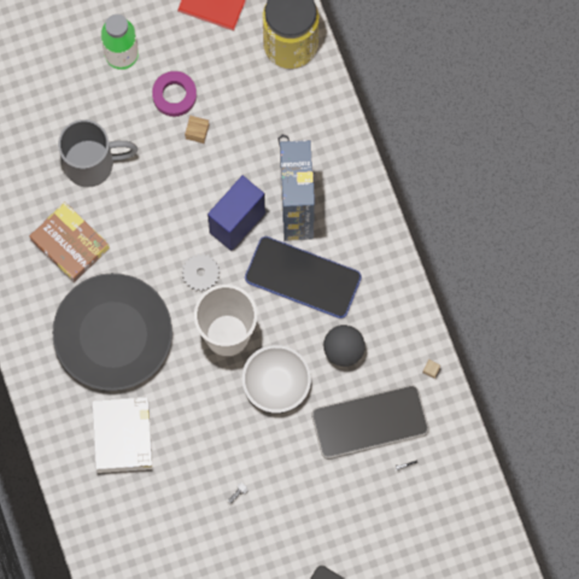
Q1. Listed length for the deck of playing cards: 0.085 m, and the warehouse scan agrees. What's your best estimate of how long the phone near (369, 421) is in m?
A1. around 0.14 m

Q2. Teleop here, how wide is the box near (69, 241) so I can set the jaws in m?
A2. around 0.09 m

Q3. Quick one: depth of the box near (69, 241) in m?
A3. around 3.69 m

